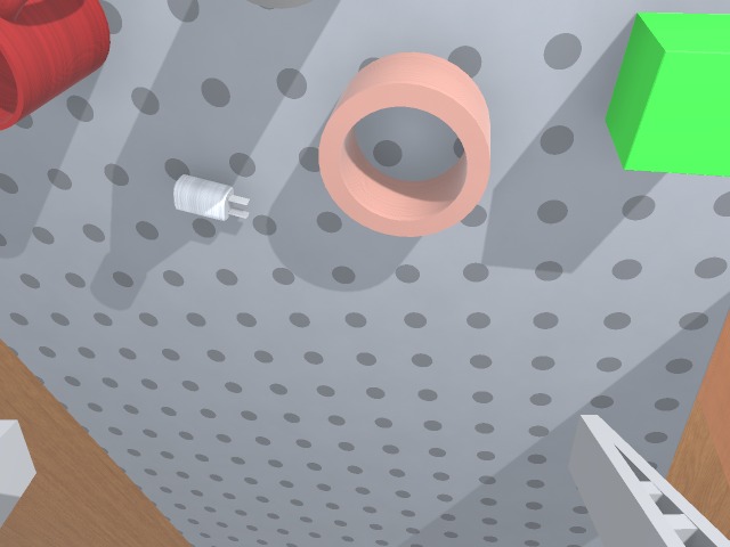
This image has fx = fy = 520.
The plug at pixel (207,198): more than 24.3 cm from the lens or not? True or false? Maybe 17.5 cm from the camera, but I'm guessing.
True
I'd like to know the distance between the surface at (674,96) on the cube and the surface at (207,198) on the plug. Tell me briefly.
Looks like 29.8 cm.
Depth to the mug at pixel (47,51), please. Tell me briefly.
28.3 cm or so.
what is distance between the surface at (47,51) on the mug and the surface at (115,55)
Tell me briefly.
Roughly 6.4 cm.
